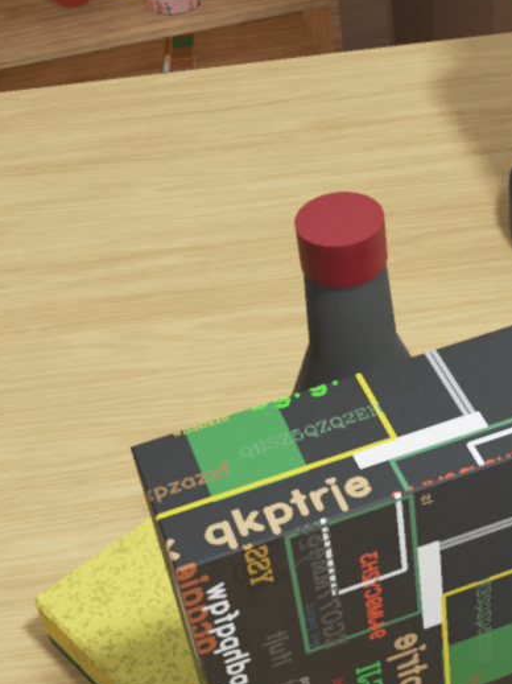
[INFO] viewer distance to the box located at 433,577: 16.8 in.
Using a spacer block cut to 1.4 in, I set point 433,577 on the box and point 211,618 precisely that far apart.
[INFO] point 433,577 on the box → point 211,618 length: 1.4 in.
